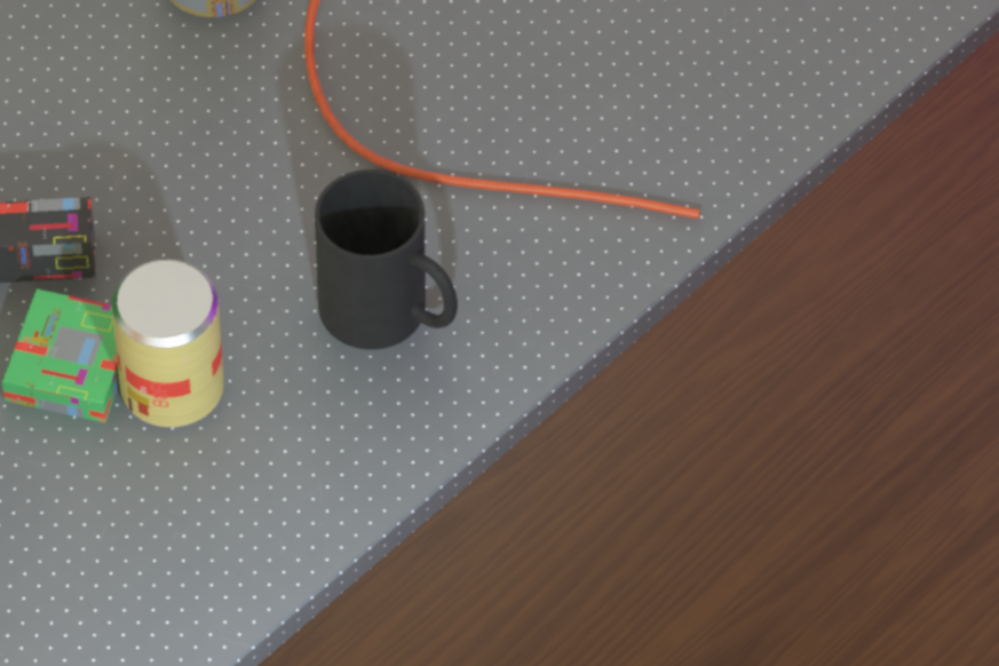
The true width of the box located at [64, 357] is 0.07 m.
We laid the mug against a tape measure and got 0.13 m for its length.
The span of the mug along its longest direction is 0.13 m.
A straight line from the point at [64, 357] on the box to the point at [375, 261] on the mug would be 0.24 m long.
